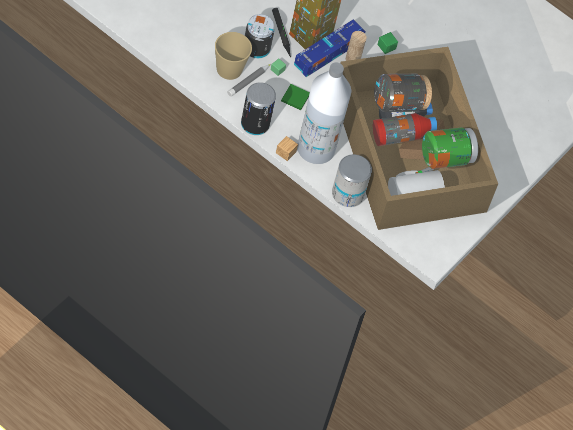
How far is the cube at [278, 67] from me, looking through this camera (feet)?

approximately 15.6 ft

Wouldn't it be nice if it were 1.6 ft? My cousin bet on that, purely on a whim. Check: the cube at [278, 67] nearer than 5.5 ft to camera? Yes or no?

no

